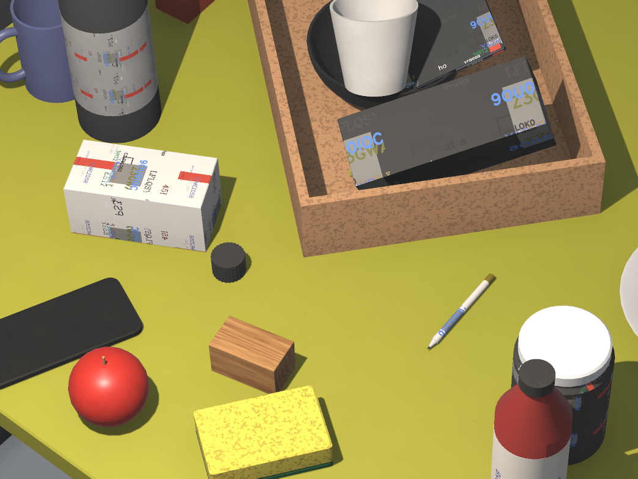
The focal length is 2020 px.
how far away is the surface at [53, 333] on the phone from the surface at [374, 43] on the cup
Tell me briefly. My estimate is 1.4 ft.
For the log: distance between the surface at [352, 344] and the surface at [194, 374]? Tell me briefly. Looks like 0.5 ft.
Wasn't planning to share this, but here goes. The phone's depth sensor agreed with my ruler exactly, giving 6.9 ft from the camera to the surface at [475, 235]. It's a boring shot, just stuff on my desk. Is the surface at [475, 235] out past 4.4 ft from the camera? Yes
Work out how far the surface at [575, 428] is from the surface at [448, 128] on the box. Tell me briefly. 1.2 ft
